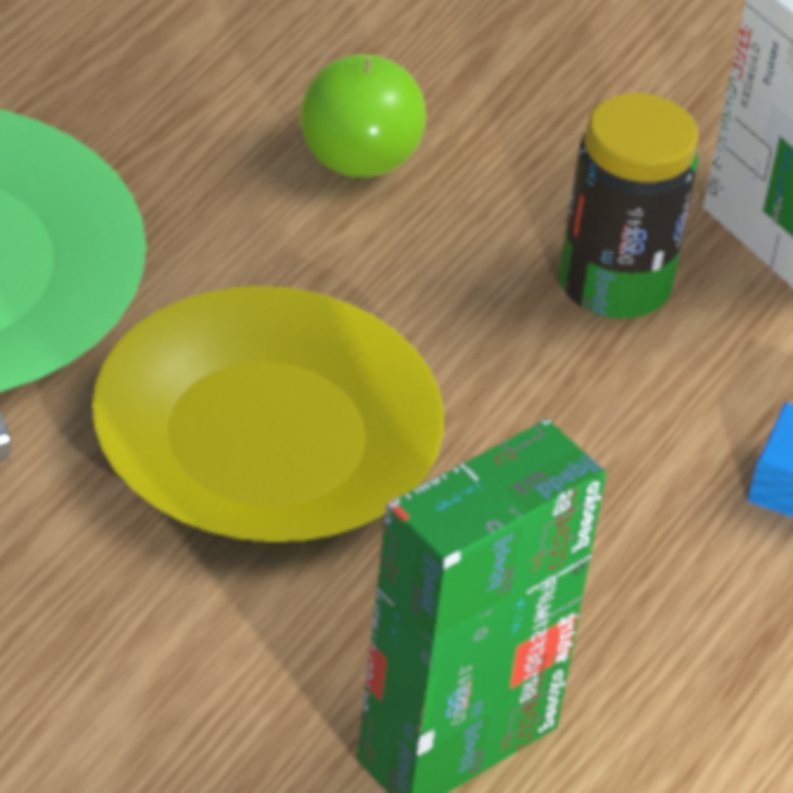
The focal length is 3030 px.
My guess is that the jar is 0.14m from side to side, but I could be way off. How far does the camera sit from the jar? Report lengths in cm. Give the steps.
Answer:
True span: about 6.0 cm
Edge pixels: (572, 194), (684, 216)
Span in pixels = sqrt((684 - 572)^2 + (216 - 194)^2) = 114 px
Depth = focal length * true span / span in pixels = 3030 * 6.0 / 114 = 159.5 cm
